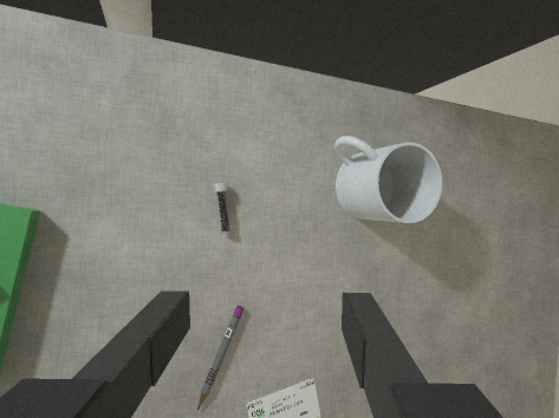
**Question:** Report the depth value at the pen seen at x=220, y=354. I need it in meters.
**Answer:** 0.381

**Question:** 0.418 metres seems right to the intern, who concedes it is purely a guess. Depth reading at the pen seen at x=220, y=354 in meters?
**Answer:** 0.381

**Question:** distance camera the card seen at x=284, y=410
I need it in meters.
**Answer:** 0.415

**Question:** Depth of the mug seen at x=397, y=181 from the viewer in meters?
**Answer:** 0.443

